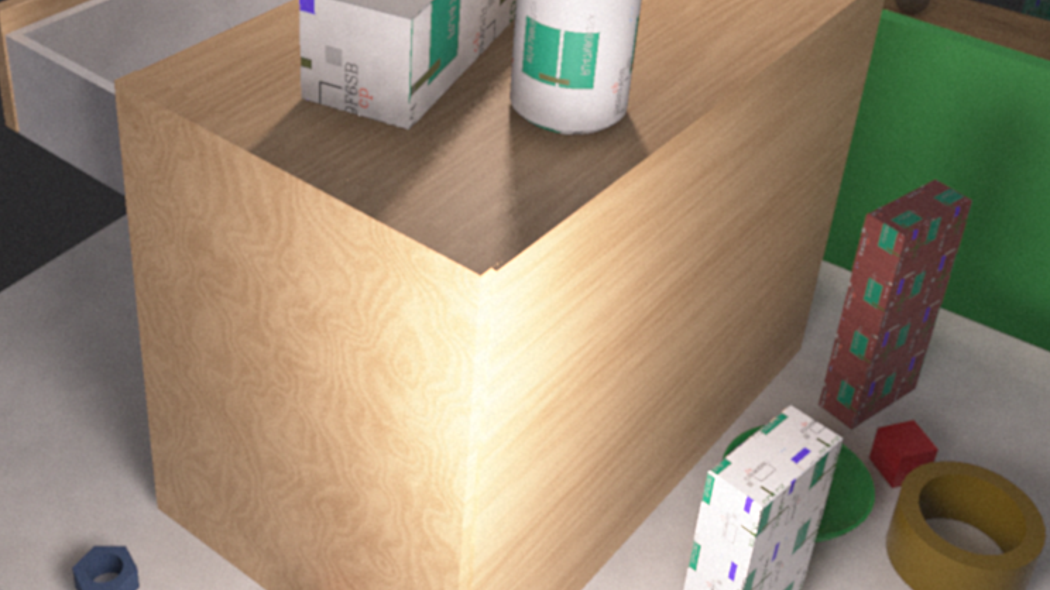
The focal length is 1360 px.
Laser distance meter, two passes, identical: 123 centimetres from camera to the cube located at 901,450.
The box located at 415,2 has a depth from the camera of 89 centimetres.
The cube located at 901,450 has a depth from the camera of 123 centimetres.
